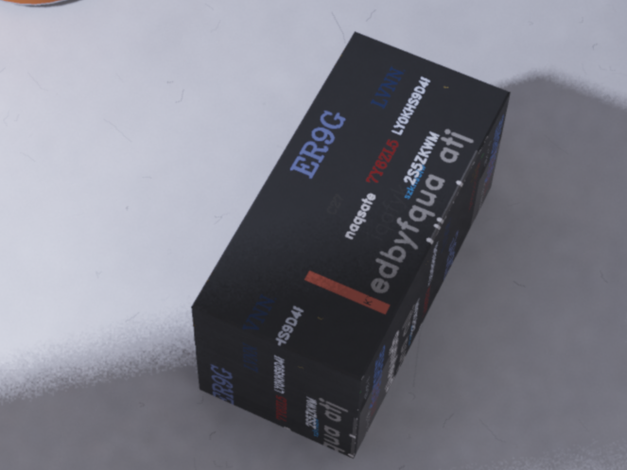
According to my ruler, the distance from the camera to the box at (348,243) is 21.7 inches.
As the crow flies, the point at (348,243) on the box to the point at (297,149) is 1.6 inches.
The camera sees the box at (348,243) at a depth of 21.7 inches.
